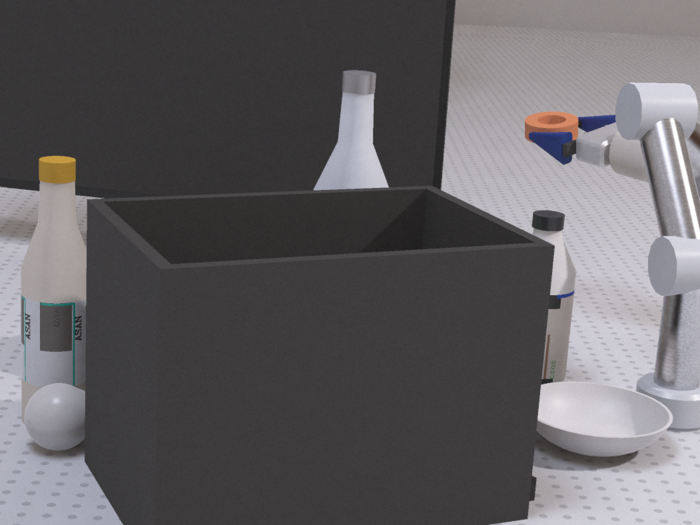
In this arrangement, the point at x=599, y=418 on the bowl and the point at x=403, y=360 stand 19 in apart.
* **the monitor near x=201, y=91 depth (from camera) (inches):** 92
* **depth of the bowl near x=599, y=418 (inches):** 72
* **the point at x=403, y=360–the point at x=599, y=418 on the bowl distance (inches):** 19
